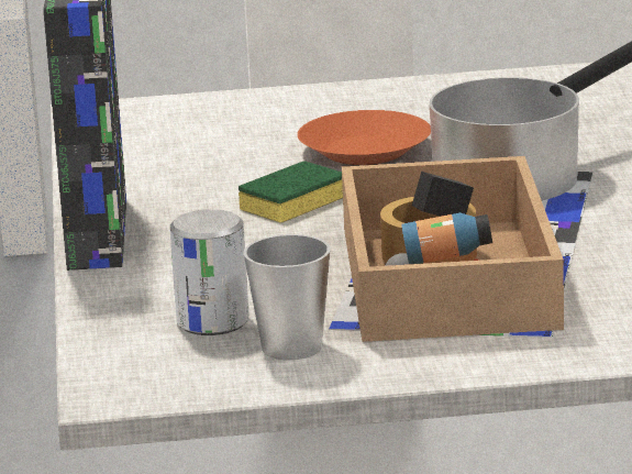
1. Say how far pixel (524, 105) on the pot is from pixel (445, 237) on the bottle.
~0.45 m
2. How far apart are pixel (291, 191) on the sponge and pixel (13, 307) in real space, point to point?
They're about 2.01 m apart.
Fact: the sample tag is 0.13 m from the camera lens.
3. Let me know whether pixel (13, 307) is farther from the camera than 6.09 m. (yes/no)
no
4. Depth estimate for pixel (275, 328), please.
The camera is 2.39 m from pixel (275, 328).
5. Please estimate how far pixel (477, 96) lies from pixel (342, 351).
~0.57 m
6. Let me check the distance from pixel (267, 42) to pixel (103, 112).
Just about 1.39 m.
